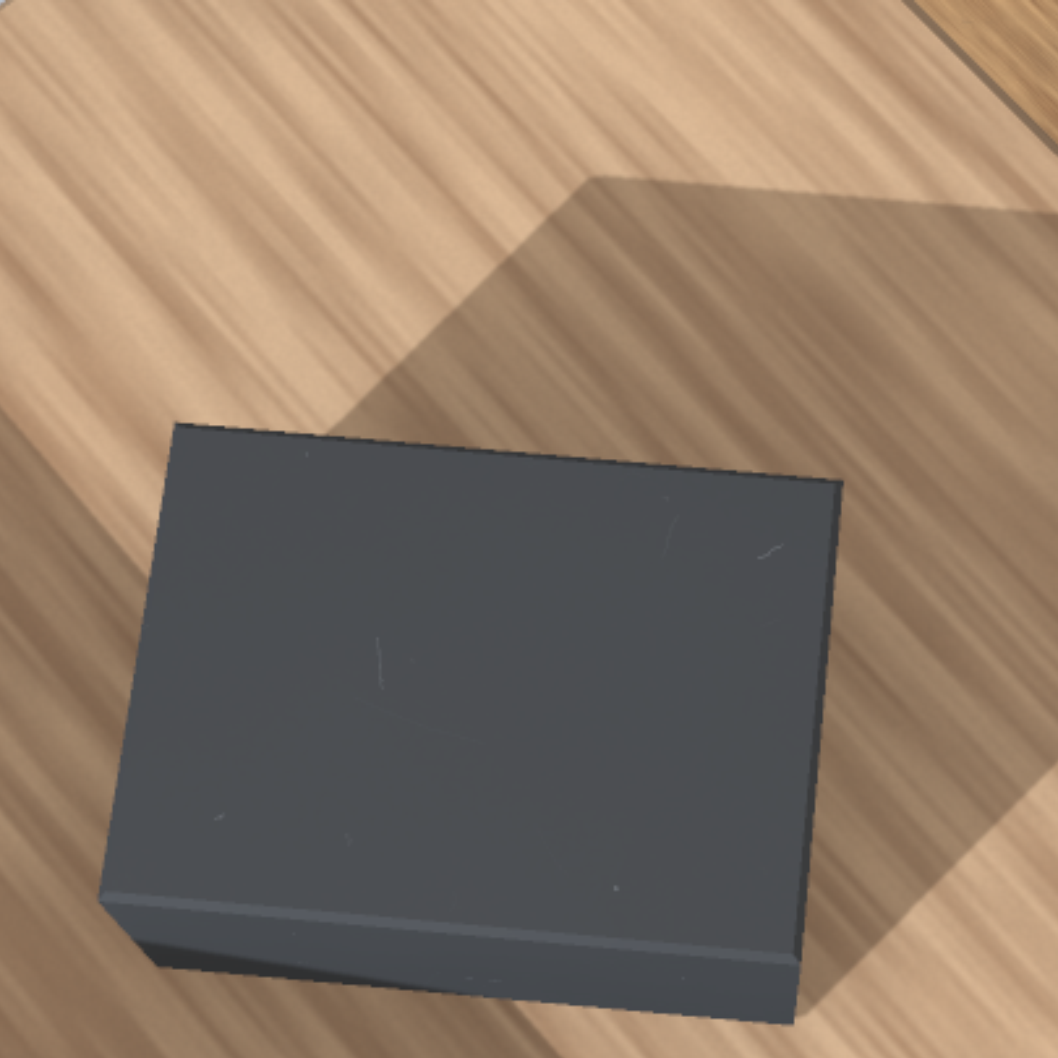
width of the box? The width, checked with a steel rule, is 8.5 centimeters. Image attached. 8.5 centimeters.
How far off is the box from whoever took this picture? 34.3 centimeters.
